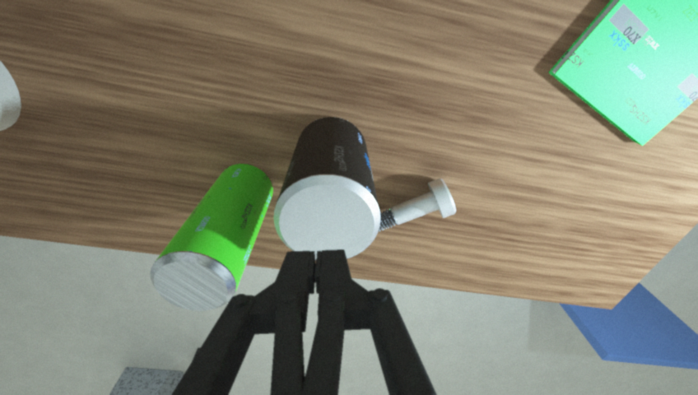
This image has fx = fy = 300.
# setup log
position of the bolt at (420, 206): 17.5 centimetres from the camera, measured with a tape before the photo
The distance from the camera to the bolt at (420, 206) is 17.5 centimetres.
